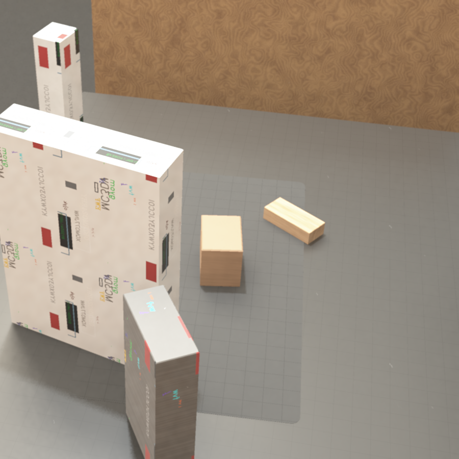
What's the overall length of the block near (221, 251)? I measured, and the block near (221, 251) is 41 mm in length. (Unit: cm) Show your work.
Physical span = 4.1 cm (as stated)
No estimate is needed, so the answer is 4.1 cm.
